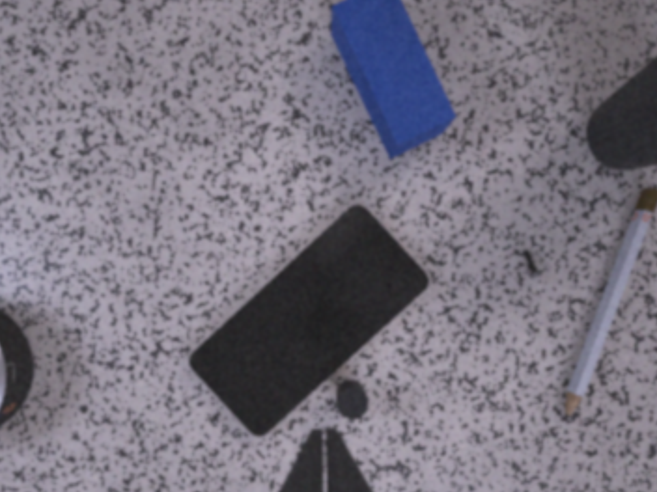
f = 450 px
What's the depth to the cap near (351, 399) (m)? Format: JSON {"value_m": 0.256}
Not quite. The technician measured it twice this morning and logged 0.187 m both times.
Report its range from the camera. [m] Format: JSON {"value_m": 0.187}
